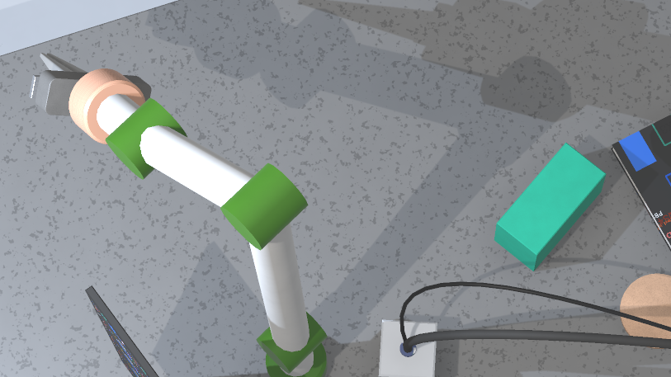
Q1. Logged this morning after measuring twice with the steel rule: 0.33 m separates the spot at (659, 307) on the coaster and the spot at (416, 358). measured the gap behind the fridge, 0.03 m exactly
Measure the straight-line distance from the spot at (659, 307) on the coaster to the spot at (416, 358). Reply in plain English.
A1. Straight line: 0.33 m.

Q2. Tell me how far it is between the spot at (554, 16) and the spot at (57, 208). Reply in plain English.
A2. Straight line: 0.69 m.

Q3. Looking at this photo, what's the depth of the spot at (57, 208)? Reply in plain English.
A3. That's 3.06 m.

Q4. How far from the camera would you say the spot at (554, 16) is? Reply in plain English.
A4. 3.12 m from the camera.

